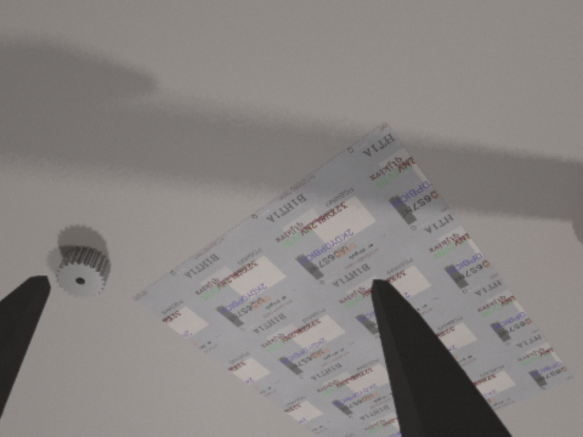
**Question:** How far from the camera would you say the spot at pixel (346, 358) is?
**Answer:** 0.397 m

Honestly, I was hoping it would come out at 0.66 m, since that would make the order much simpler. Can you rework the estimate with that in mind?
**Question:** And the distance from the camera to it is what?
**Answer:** 0.397 m

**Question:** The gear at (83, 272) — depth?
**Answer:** 0.311 m

